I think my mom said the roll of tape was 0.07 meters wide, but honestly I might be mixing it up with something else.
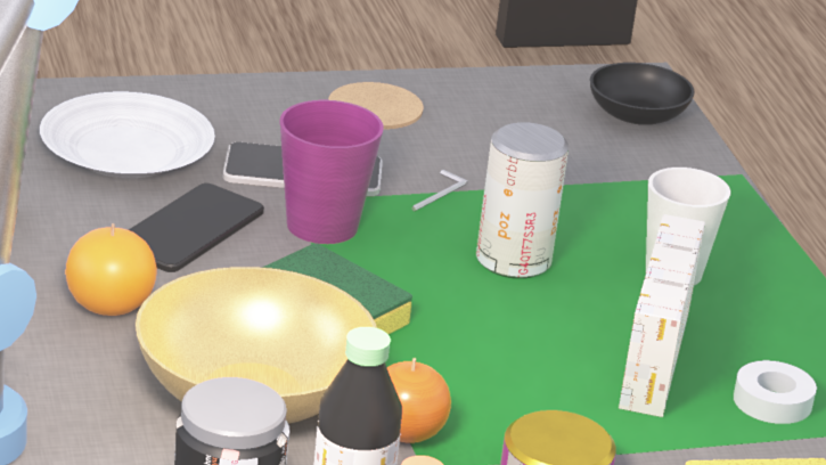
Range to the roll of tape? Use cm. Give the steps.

Actual size ≈ 6.1 cm
Endpoints: (737, 383), (812, 400)
Size in the image = √((812 − 737)² + (400 − 383)²) = 77 px
Focal length ≈ 2510 px
Depth = focal length × actual size ÷ size in the image = 2510 × 6.1 ÷ 77 = 198.8 cm
